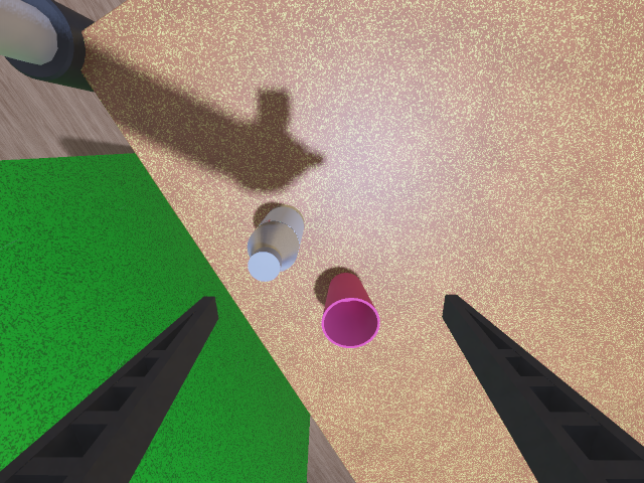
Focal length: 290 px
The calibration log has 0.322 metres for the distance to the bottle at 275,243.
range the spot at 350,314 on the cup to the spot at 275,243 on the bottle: 0.214 metres
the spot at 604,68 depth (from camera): 0.391 metres
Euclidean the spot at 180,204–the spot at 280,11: 0.302 metres
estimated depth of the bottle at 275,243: 0.322 metres
